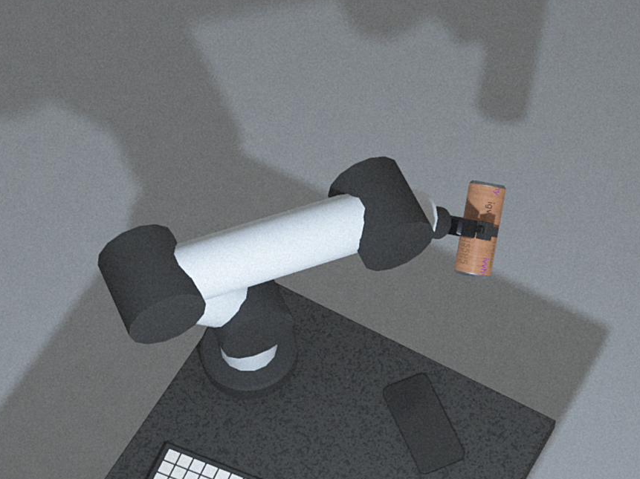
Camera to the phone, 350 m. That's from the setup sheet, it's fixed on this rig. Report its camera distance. I think there's been a mix-up: it looks like 2.6 m, not 350 m.
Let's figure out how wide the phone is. ~0.07 m
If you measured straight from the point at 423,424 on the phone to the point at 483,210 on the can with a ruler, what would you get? ~0.31 m
